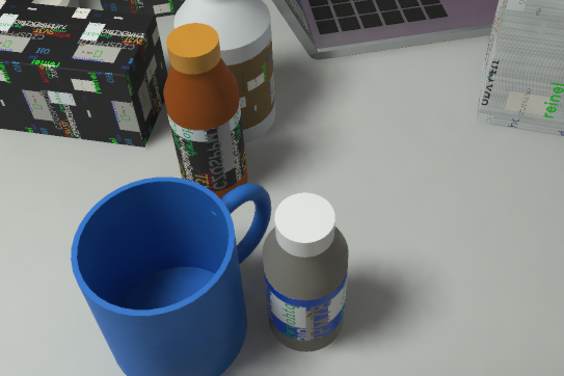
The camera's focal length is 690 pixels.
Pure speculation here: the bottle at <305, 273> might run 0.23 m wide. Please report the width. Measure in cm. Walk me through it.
Distance: about 35.9 cm
Opposite edges: (264, 272), (346, 272)
Size in pixels = 346 - 264 = 82 px
Physical size = distance * size in pixels / focal length = 35.9 * 82 / 690 = 4.3 cm
